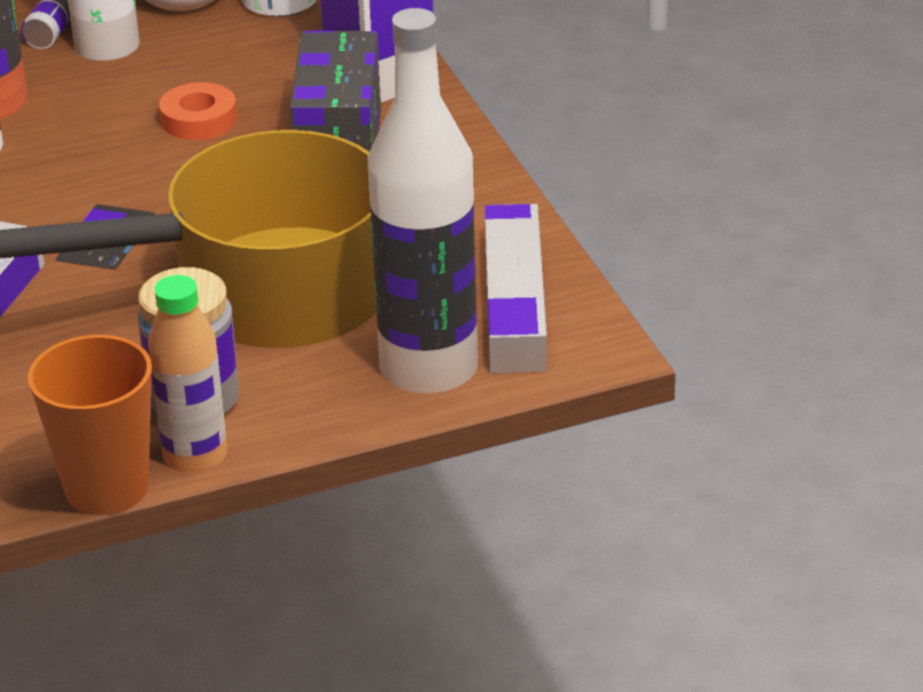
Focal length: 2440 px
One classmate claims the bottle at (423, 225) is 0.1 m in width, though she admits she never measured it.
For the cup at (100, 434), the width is 0.07 m.
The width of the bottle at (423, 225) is 0.07 m.
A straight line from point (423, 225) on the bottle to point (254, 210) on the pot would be 0.29 m long.
